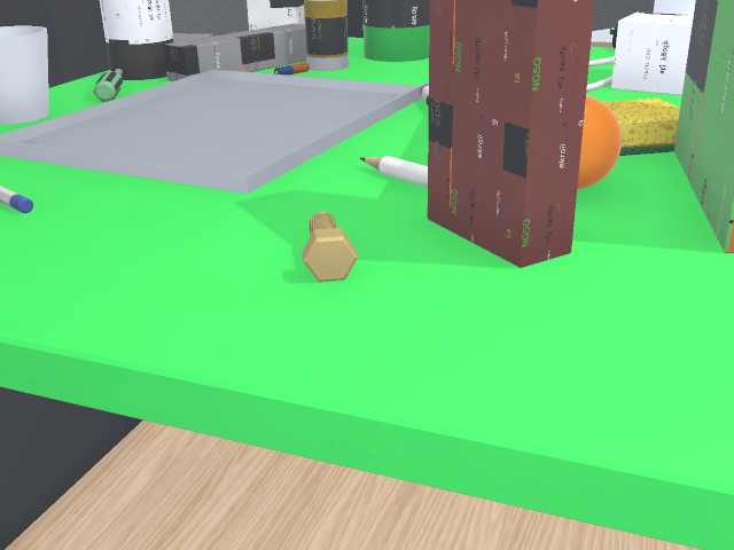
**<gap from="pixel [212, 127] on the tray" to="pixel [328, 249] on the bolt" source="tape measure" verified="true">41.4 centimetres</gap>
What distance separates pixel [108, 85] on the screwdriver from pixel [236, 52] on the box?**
21.1 centimetres

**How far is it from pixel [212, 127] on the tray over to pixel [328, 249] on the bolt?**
41.4 centimetres

